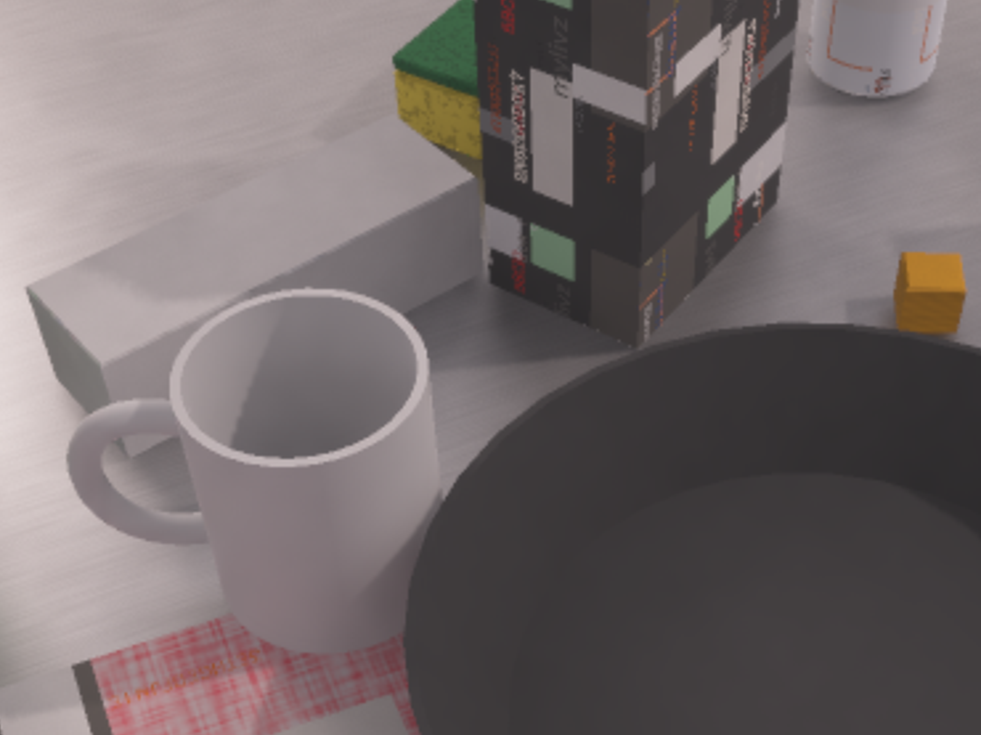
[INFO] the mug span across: 9 centimeters
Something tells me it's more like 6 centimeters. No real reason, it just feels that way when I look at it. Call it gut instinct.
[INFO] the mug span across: 9 centimeters
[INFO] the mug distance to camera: 45 centimeters
